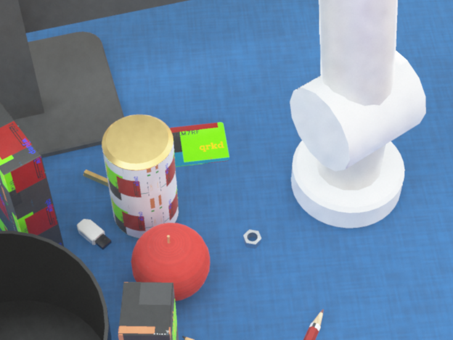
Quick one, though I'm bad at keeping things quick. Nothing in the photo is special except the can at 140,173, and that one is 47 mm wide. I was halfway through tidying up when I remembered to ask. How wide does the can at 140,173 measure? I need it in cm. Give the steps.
Real span ≈ 4.7 cm (as stated)
Answer: 4.7 cm
